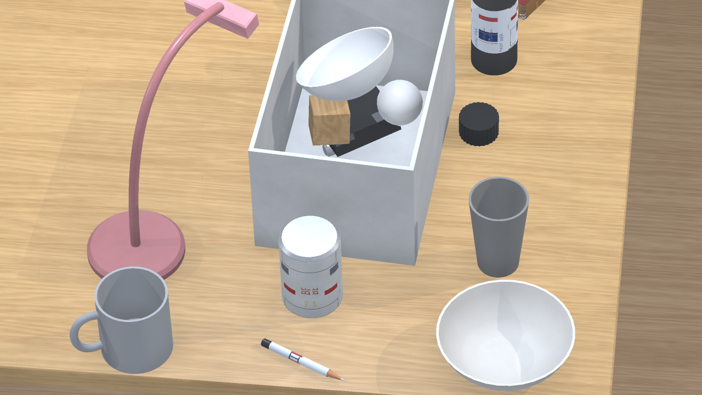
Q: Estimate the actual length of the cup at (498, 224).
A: 0.13 meters.
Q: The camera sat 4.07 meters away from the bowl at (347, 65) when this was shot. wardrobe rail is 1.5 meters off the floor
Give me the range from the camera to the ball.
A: 4.01 meters.
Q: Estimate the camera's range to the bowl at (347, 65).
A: 4.07 meters.
